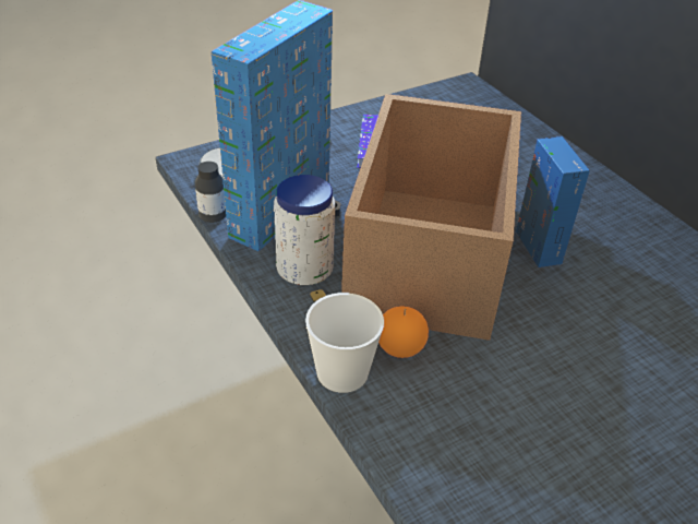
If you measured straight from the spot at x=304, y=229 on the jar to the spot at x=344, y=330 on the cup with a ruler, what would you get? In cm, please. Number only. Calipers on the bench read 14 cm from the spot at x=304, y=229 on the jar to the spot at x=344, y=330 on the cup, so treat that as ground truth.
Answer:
14
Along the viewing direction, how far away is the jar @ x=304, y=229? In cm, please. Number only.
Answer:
96.3
